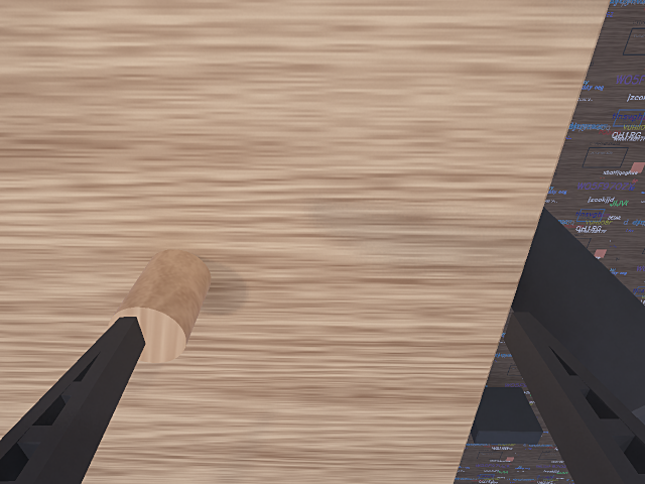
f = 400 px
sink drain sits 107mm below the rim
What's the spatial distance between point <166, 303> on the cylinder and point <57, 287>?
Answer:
91mm
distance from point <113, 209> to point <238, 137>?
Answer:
75mm
